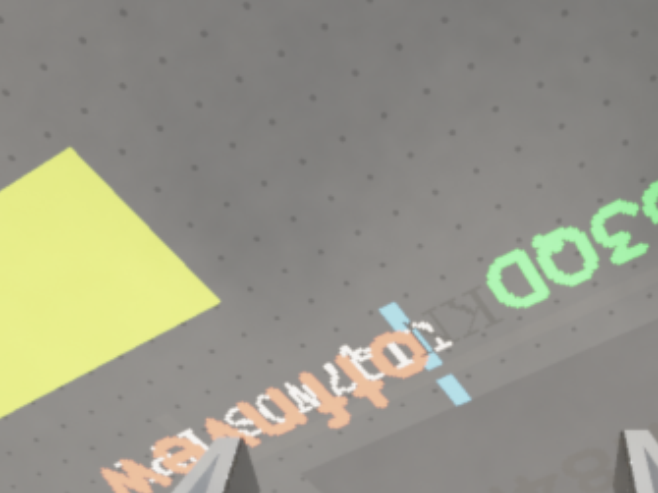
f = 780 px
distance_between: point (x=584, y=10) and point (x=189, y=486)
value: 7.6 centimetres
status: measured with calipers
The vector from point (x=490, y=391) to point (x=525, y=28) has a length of 6.1 centimetres.
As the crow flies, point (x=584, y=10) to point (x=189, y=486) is 7.6 centimetres.
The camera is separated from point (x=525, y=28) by 9.6 centimetres.
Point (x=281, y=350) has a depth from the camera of 12.9 centimetres.
